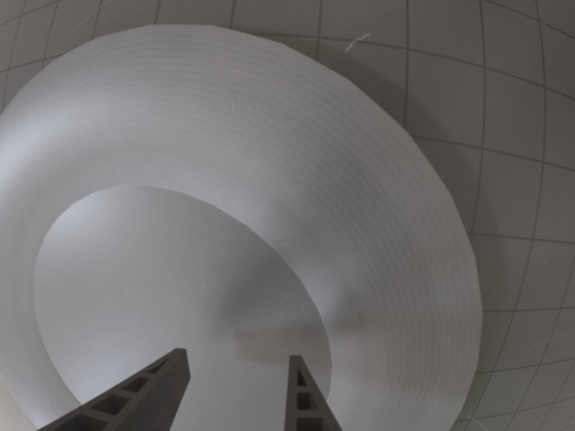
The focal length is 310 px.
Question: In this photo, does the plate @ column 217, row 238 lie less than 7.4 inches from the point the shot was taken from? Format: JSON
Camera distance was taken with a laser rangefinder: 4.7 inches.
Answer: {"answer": true}

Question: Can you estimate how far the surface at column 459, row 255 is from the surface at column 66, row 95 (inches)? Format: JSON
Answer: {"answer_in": 6.6}

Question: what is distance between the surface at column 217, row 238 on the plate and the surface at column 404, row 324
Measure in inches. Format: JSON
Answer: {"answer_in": 3.1}

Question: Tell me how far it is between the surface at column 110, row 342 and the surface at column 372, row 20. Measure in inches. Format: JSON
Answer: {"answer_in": 7.5}

